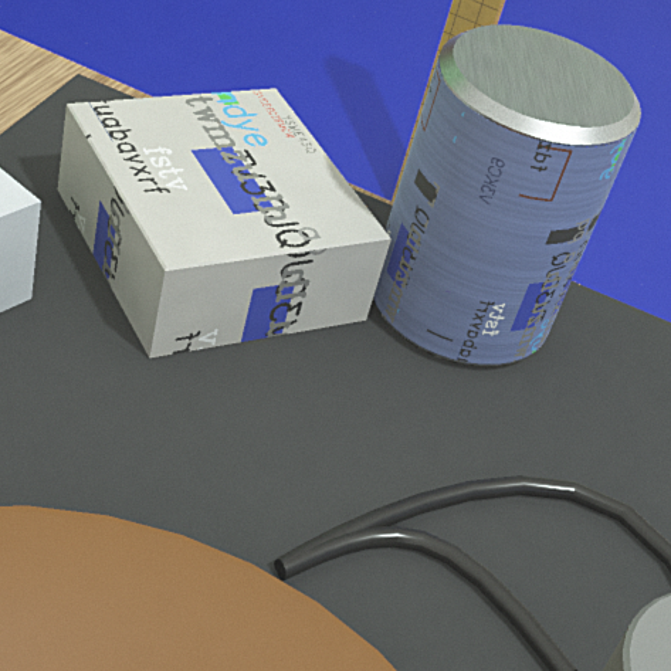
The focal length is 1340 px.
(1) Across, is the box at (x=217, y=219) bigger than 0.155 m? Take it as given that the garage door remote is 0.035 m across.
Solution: no
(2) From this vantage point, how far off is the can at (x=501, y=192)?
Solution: about 0.457 m
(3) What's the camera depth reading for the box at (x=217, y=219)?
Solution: about 0.475 m
